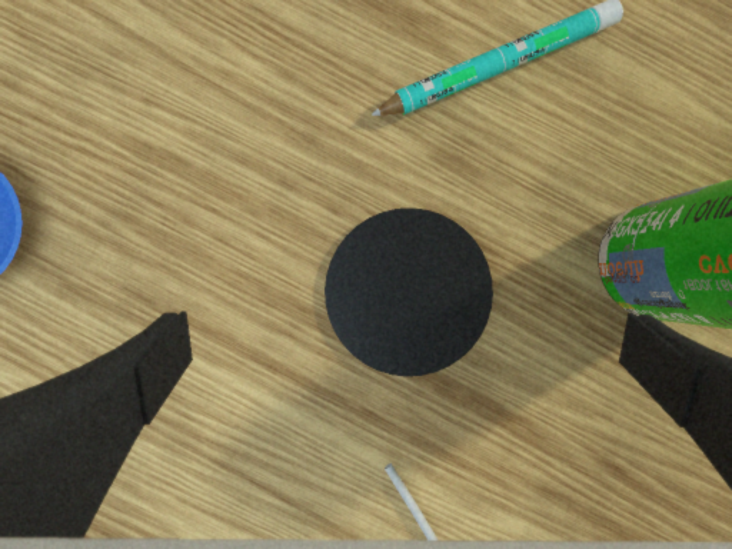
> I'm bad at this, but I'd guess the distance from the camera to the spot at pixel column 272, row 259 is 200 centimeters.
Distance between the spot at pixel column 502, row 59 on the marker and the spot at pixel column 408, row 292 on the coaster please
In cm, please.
13.7 centimeters.
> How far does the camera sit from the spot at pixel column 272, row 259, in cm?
28 centimeters.
